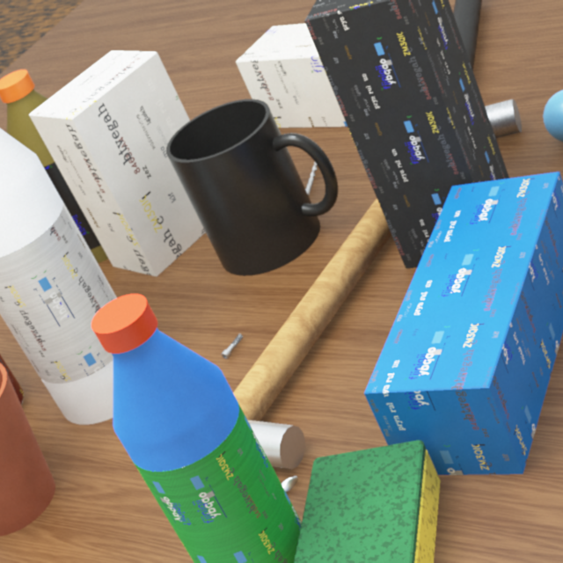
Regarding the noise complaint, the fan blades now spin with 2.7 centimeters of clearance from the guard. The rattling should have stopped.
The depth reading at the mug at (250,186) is 94.8 centimeters.
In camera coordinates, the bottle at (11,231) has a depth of 83 centimeters.
